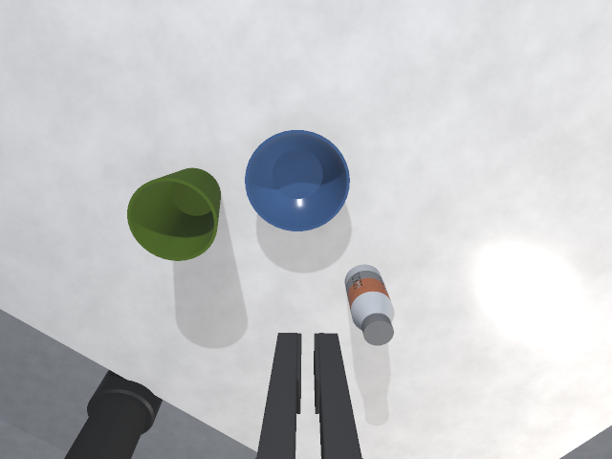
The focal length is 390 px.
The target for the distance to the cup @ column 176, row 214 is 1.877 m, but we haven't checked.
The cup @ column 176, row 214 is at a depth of 0.424 m.
